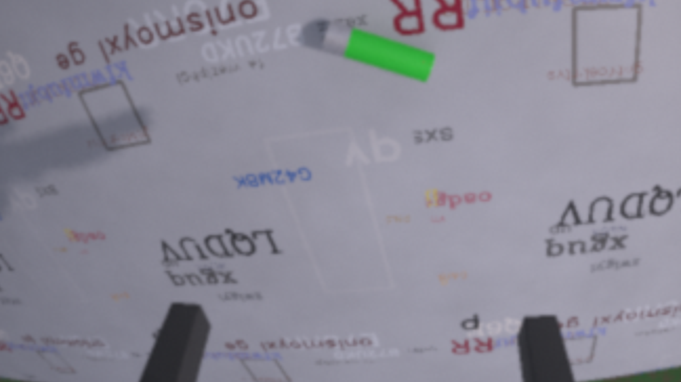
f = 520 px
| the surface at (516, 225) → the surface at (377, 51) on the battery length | 6 inches |
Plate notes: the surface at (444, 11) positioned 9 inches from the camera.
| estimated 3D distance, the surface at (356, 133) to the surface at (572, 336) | 10 inches |
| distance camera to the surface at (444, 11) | 9 inches |
